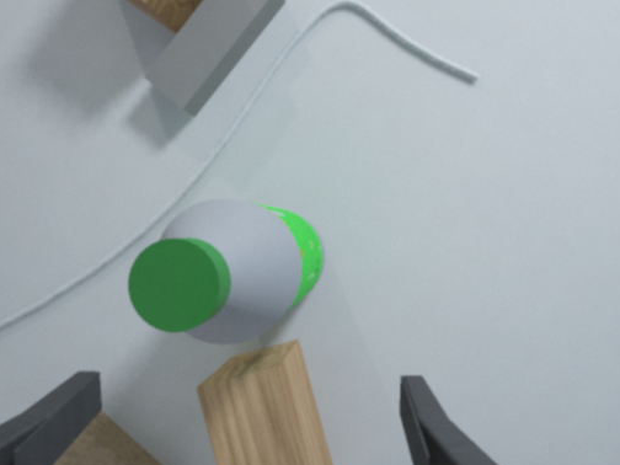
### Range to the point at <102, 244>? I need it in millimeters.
Roughly 354 mm.

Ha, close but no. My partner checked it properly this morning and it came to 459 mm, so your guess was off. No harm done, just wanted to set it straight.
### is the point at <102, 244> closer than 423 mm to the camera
No.

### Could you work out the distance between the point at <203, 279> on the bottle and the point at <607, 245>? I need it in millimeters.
Roughly 340 mm.

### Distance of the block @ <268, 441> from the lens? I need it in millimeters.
Roughly 350 mm.

